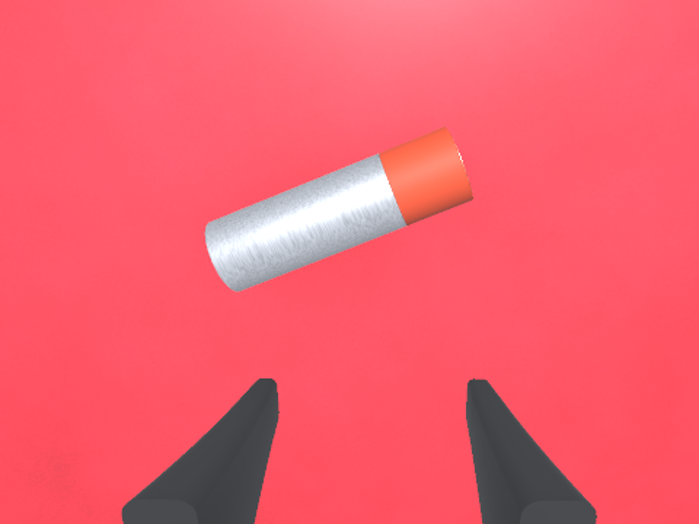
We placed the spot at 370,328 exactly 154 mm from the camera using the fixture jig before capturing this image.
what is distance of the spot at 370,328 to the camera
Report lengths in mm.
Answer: 154 mm.
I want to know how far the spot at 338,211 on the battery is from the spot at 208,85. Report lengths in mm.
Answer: About 44 mm.
